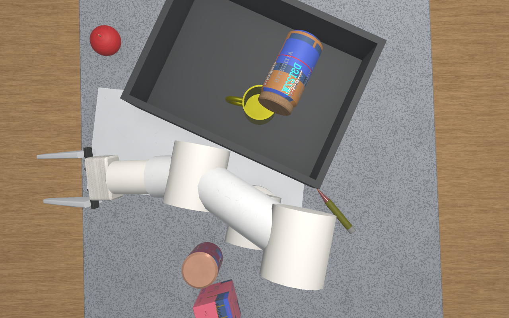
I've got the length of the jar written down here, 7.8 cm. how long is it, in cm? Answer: 7.8 cm.
